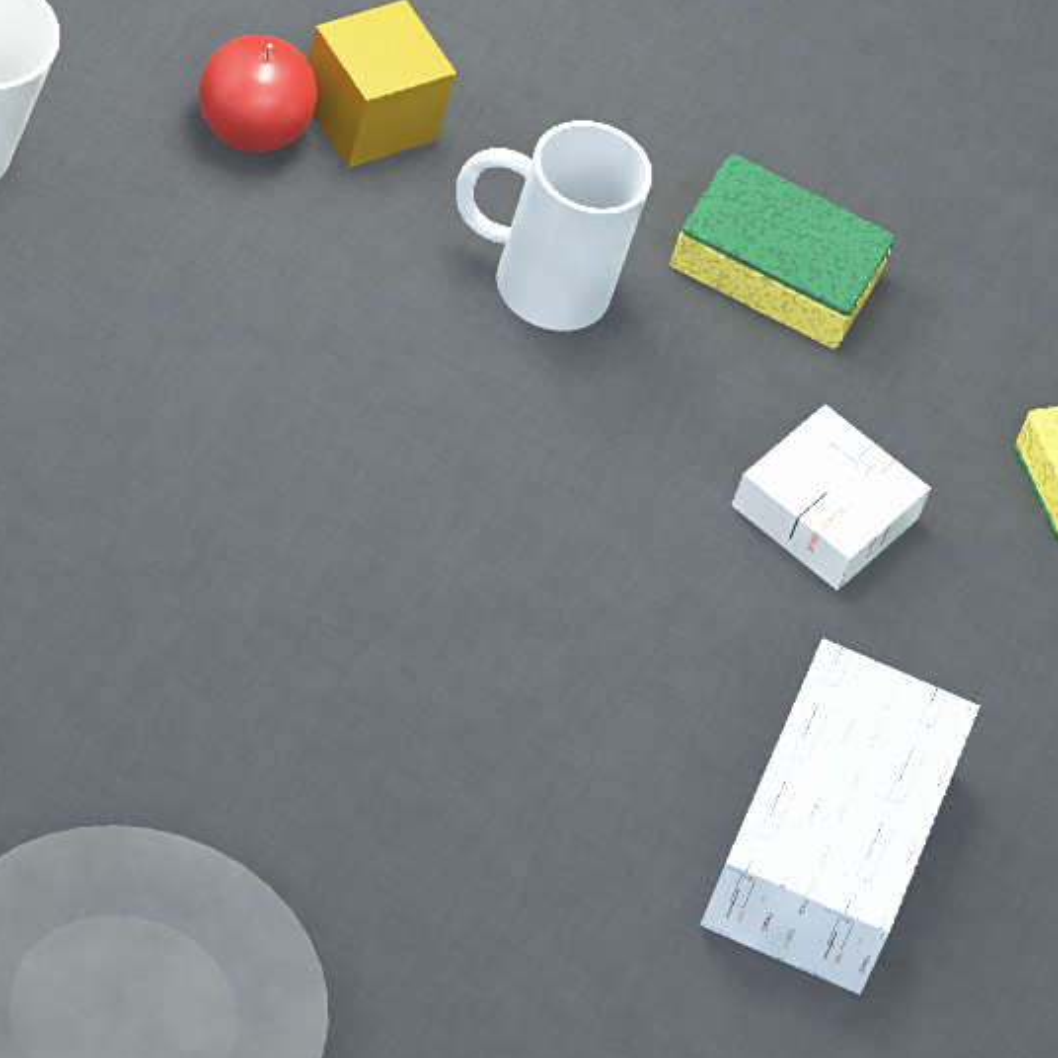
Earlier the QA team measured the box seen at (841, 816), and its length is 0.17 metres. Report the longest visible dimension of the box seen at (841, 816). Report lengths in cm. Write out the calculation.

Real size ~ 17.0 cm (your figure)
No estimate is needed, so the answer is 17.0 cm.
